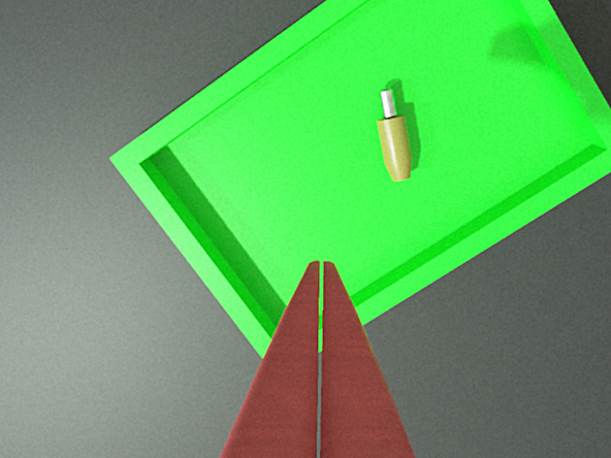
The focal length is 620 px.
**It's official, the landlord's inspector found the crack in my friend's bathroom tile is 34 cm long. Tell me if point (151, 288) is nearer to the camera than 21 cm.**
no

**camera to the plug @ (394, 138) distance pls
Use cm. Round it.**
23

